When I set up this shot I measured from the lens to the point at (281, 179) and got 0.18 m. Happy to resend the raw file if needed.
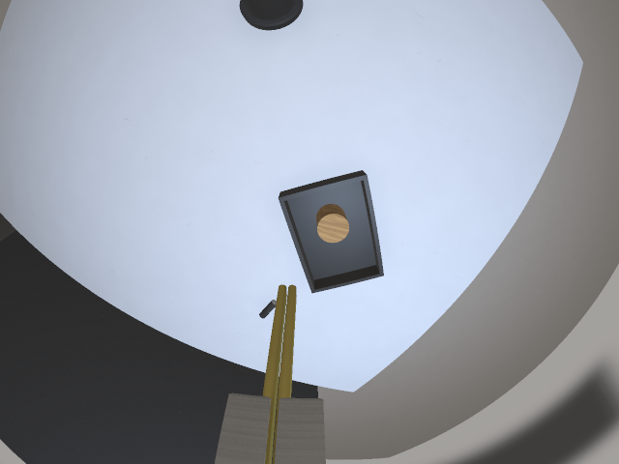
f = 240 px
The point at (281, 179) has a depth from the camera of 0.18 m.
